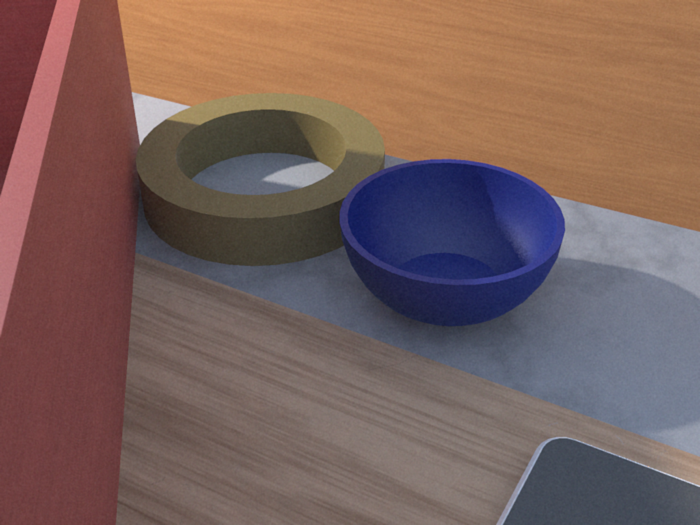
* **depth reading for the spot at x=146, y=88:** 80.1 centimeters.
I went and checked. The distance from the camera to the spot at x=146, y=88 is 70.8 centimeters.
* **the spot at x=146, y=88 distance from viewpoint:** 70.8 centimeters.
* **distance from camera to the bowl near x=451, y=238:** 34.9 centimeters.
